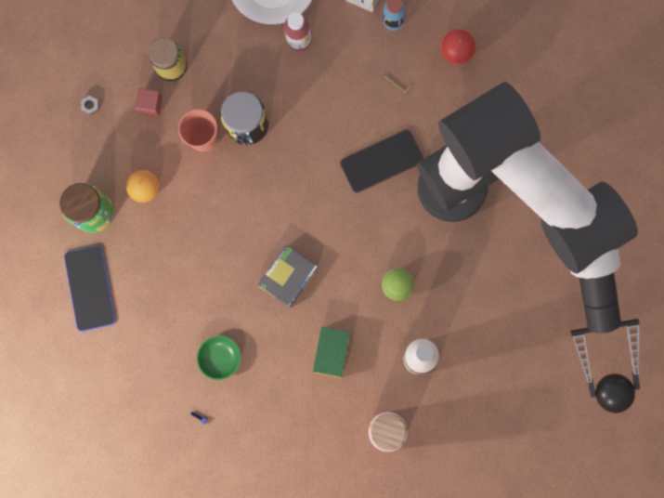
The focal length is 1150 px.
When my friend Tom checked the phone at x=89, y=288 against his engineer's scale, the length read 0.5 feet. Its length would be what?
It's 0.5 feet long.
